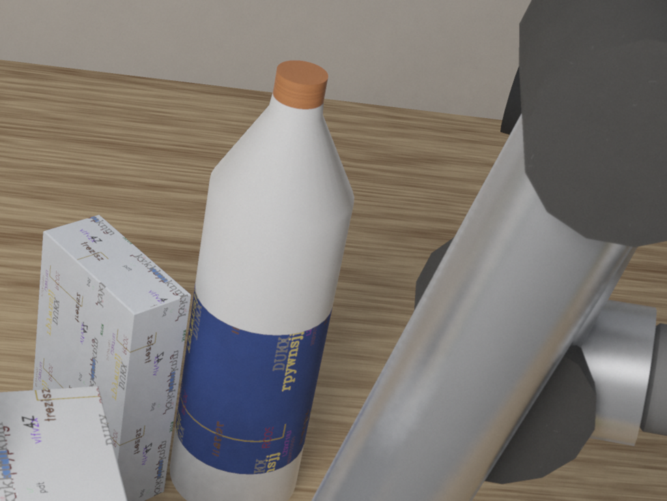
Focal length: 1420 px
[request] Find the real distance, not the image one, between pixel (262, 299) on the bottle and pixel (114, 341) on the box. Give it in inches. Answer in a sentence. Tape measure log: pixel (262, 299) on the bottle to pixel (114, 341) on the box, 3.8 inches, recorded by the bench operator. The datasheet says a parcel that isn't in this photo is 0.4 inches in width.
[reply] The answer is 3.8 inches.
